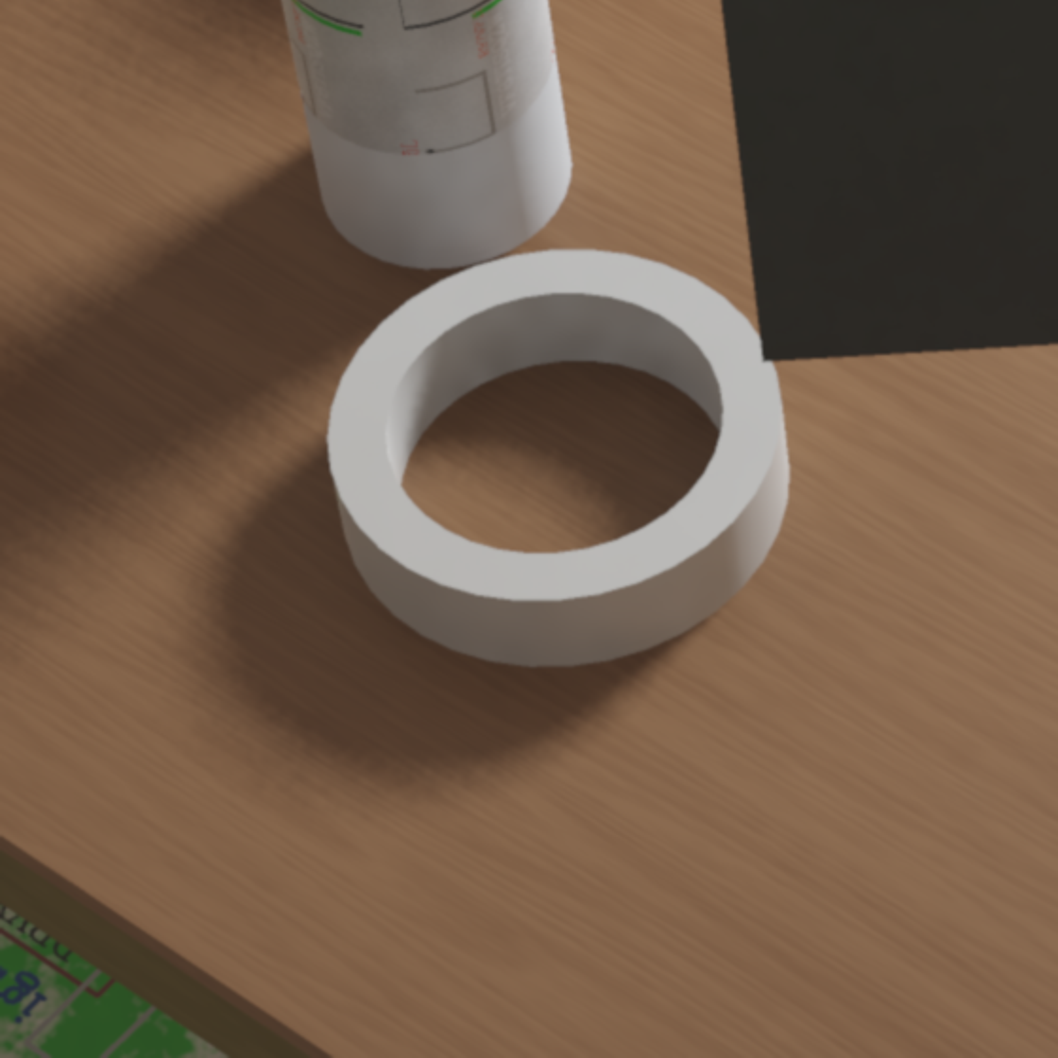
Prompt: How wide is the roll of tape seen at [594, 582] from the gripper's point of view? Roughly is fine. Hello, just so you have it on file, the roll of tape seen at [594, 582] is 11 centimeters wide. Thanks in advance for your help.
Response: 11 centimeters

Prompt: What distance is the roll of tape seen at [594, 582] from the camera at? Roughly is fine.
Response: 137 centimeters

